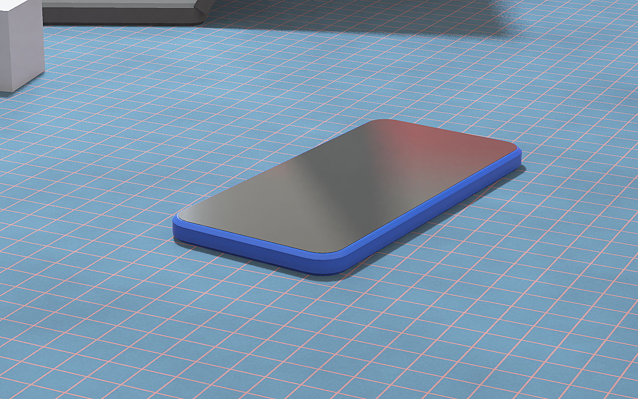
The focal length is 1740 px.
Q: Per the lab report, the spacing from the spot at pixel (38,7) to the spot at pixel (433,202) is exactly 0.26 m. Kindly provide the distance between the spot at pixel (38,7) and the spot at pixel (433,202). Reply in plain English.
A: It's 0.26 m, as stated.
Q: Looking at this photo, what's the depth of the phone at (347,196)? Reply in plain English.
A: It's 0.632 m away.
